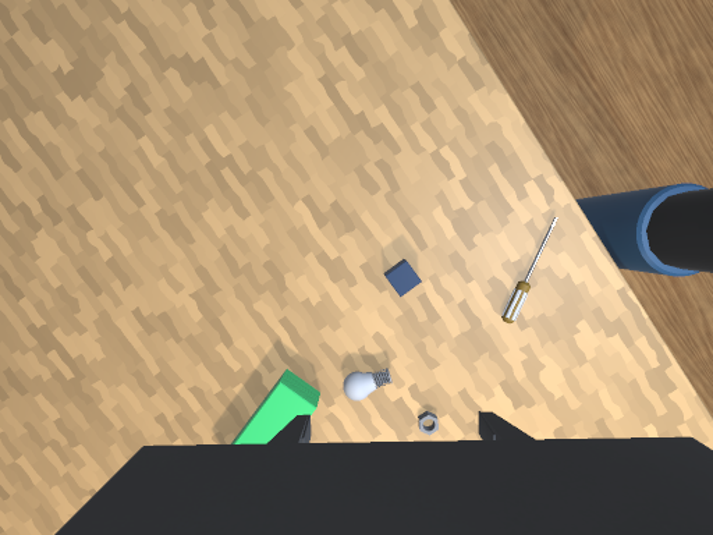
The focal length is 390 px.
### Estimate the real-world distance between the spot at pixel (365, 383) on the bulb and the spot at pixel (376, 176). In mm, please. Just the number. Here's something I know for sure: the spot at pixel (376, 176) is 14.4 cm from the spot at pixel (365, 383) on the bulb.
144

